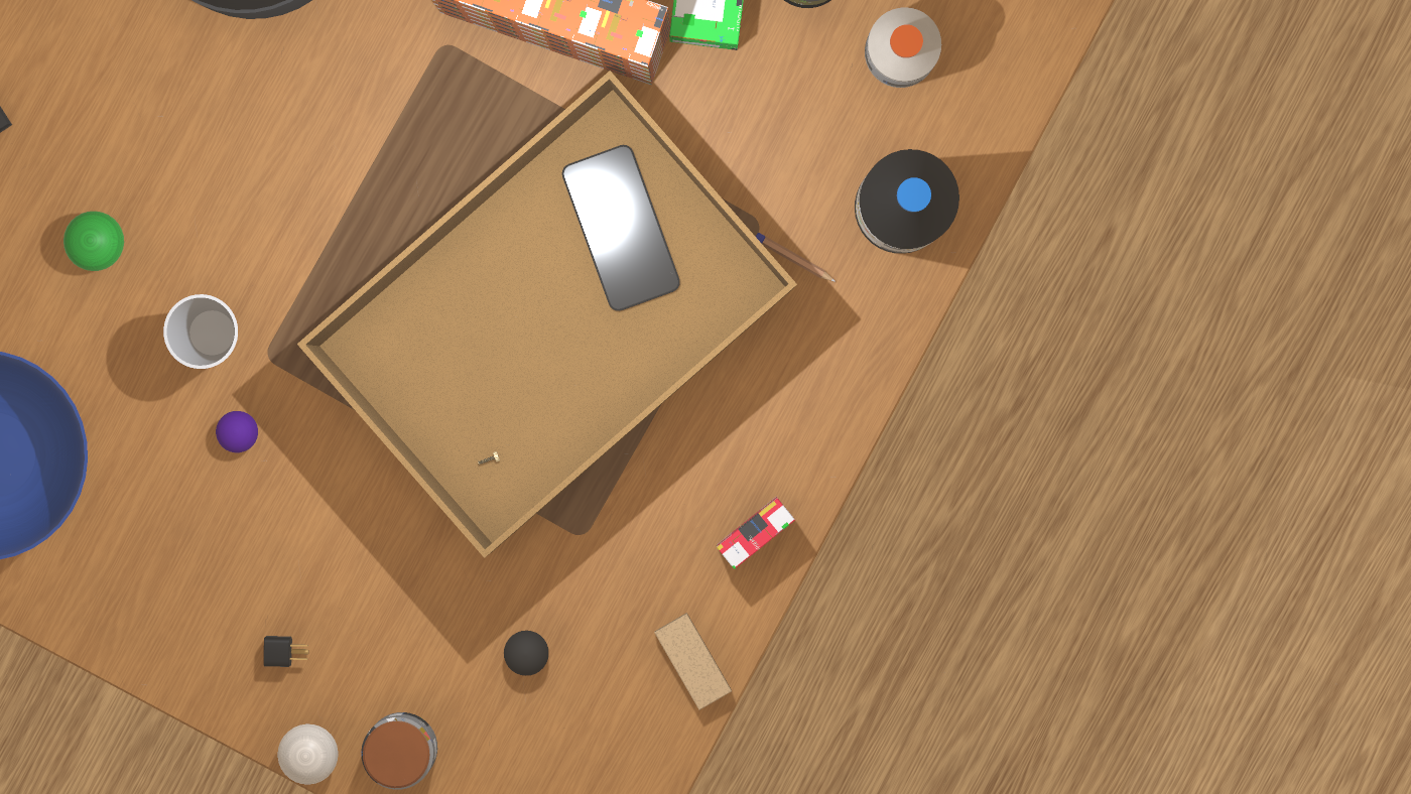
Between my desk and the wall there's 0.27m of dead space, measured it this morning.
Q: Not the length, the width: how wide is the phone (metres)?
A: 0.07
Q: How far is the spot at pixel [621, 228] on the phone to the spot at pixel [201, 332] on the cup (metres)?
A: 0.41
